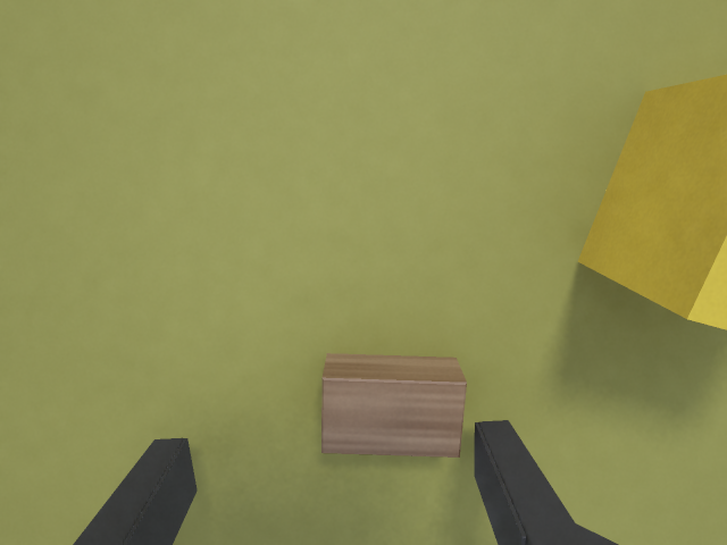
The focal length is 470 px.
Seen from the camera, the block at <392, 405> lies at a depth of 103 millimetres.
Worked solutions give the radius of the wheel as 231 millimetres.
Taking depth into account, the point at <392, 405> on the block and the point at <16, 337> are 92 millimetres apart.
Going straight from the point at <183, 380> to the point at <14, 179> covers 59 millimetres.
